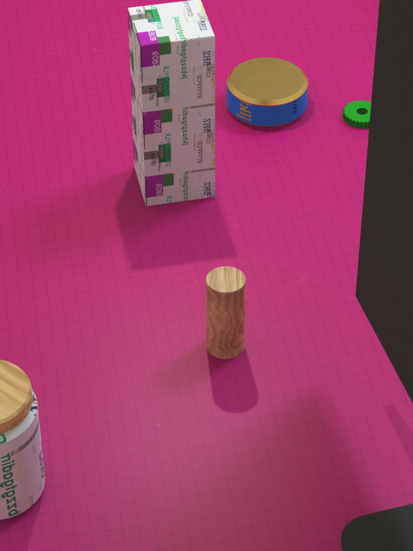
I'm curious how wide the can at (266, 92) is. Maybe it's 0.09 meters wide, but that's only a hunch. 0.08 meters.
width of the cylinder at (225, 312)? 0.03 meters.
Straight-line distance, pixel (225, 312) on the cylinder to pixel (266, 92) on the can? 0.36 meters.
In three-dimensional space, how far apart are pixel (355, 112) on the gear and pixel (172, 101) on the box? 0.26 meters.
